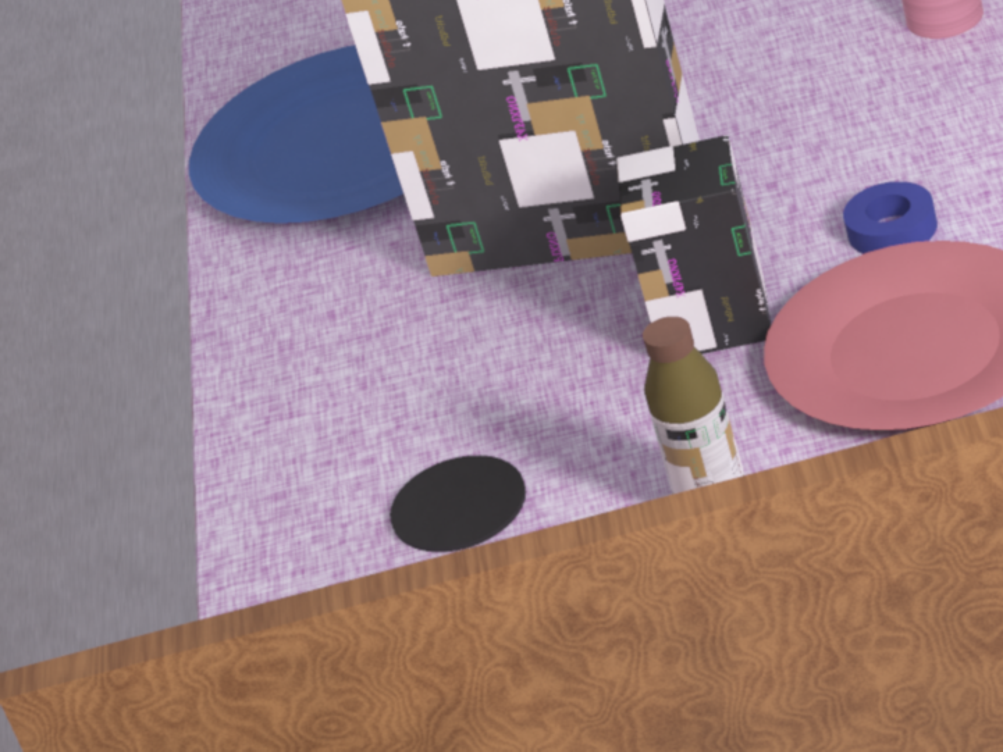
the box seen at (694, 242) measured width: 0.08m
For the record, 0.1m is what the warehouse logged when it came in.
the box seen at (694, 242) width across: 0.1m
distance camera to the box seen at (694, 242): 2.54m
